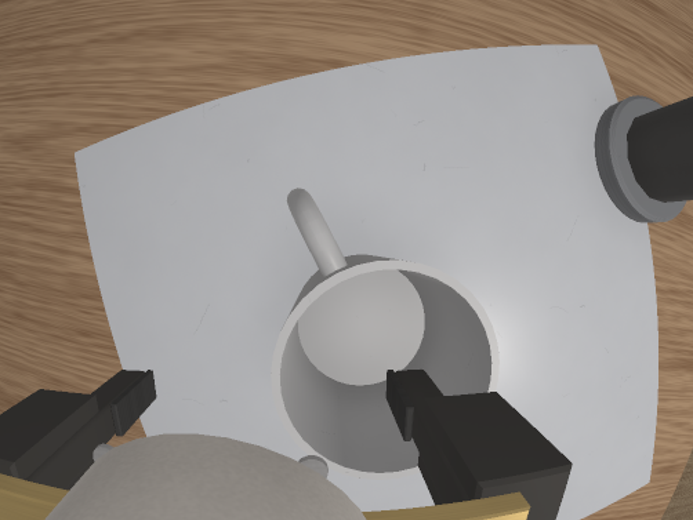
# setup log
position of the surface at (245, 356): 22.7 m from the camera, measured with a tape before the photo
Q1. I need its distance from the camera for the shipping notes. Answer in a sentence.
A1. I think there's been a mix-up: it looks like 22.7 centimeters, not 22.7 m.

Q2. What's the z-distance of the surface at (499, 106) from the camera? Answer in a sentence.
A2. The depth is 23.2 centimeters.

